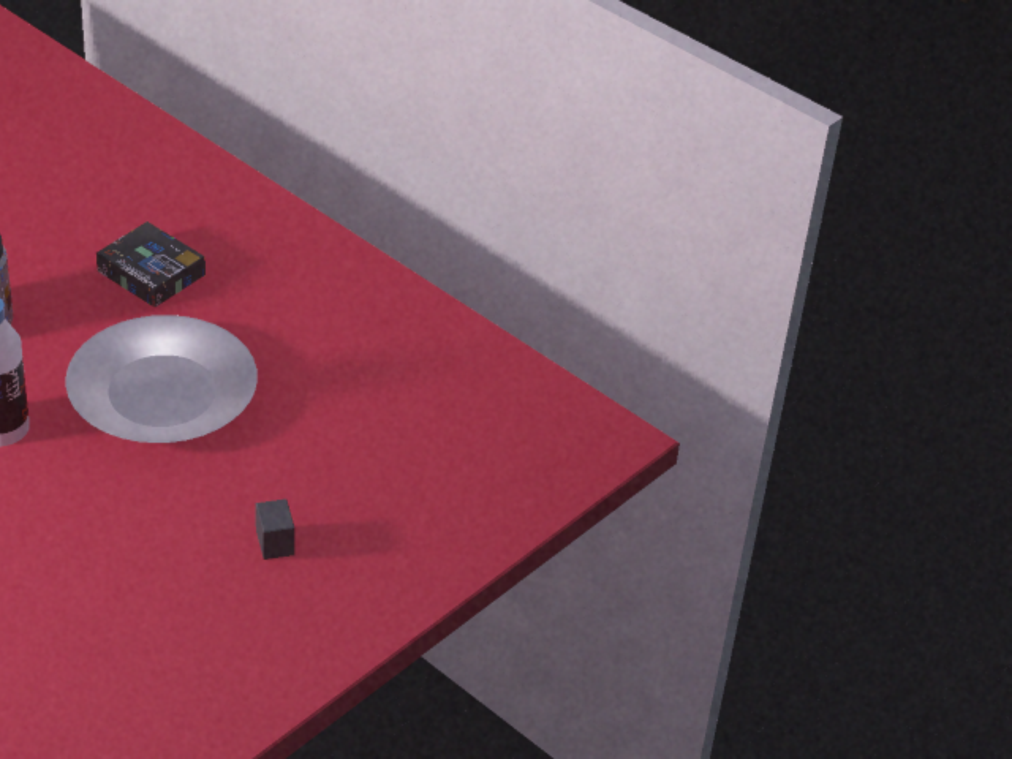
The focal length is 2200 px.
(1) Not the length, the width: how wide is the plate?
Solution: 0.17 metres.
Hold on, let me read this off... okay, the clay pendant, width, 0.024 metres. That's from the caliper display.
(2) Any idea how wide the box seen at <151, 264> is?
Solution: 0.09 metres.
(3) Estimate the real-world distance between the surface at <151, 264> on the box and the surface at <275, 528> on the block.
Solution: 0.39 metres.
